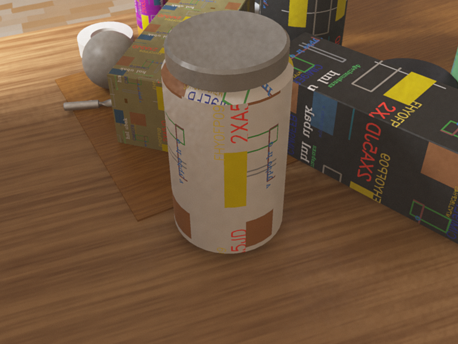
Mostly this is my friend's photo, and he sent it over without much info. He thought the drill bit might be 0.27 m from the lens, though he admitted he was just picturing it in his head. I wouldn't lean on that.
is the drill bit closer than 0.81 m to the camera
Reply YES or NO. YES
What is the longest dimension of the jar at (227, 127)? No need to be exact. 0.16 m
